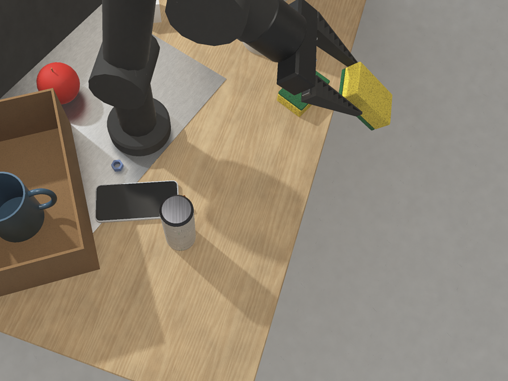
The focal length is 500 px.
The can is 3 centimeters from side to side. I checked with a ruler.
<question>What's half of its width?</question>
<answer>1.5 centimeters.</answer>
